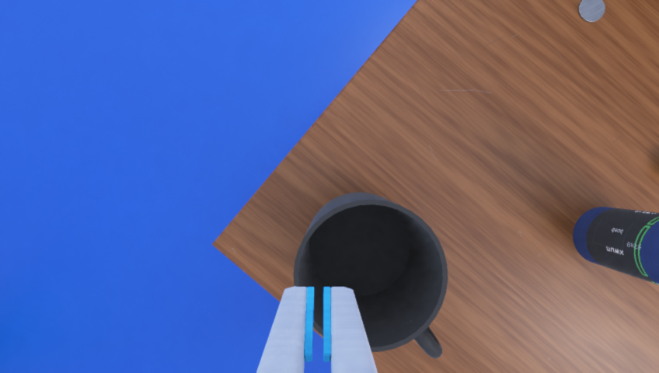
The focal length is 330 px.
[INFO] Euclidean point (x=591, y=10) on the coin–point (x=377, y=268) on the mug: 28 cm
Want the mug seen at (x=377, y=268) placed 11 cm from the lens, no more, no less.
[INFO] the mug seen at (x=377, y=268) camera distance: 28 cm
